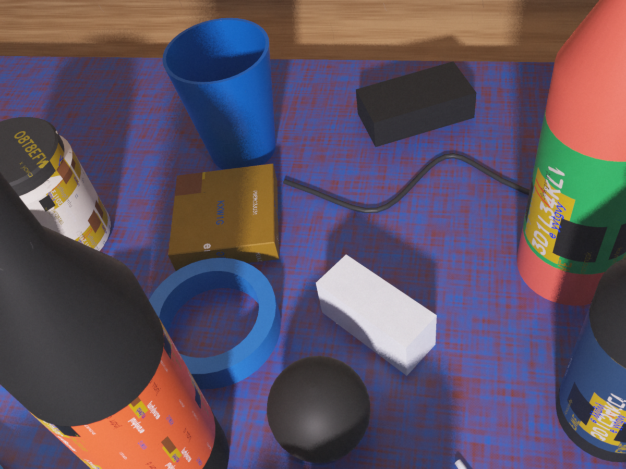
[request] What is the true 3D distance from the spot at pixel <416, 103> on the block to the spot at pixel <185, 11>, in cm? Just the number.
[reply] 33.4
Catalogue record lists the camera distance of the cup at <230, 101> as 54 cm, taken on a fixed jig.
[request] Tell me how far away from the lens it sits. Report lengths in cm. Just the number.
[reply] 54
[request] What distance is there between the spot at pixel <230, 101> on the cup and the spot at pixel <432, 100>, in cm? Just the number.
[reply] 18.6
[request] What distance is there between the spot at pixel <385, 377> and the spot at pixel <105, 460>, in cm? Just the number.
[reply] 20.3
